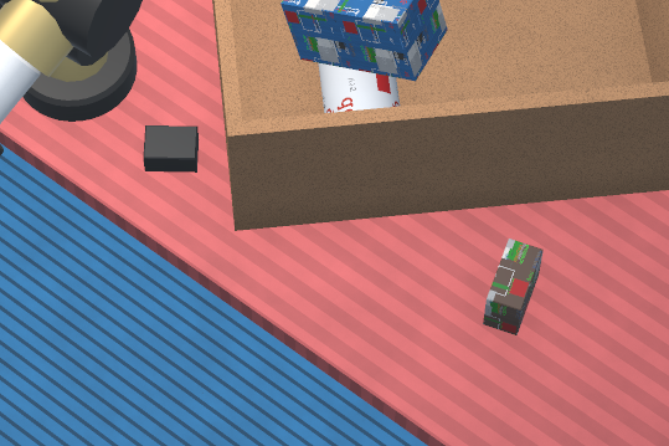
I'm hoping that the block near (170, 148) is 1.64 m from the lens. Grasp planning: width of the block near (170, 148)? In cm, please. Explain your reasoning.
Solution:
Distance ~ 210.0 cm
Edges: (144, 149), (197, 149)
Size in the image = 197 - 144 = 53 px
Focal length ~ 2390 px
Real size = distance * size in the image / focal length = 210.0 * 53 / 2390 = 4.7 cm
